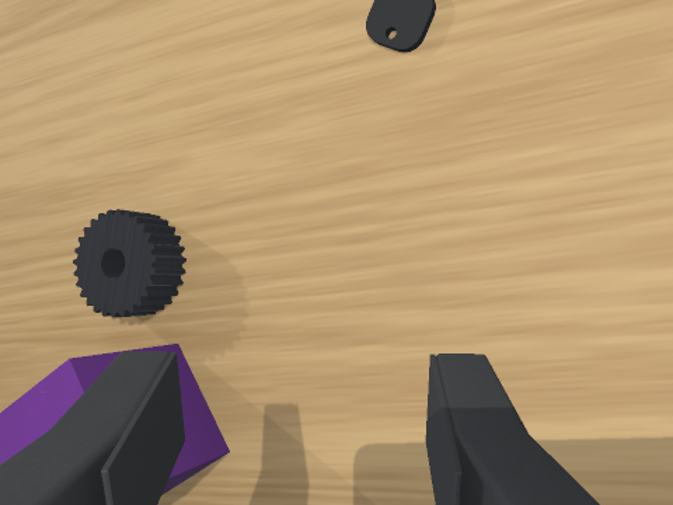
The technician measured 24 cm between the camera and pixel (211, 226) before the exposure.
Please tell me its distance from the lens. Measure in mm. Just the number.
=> 240
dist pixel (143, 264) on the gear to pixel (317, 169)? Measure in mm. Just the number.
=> 73
